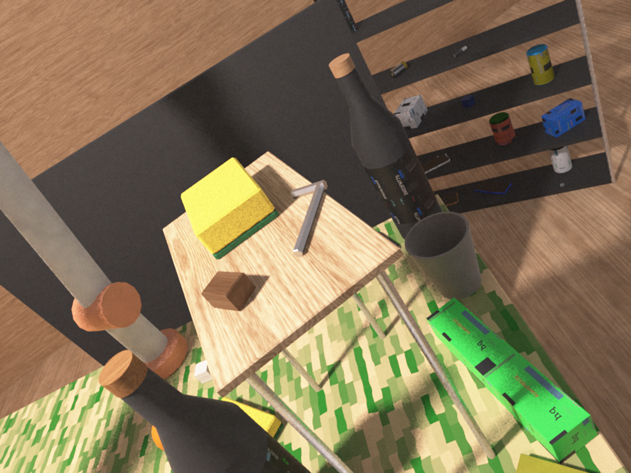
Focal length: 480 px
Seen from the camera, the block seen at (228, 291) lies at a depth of 32.3 centimetres.
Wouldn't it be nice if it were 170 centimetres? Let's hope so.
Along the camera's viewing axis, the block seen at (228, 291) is 32.3 centimetres out.
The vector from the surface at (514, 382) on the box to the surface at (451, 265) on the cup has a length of 15.9 centimetres.
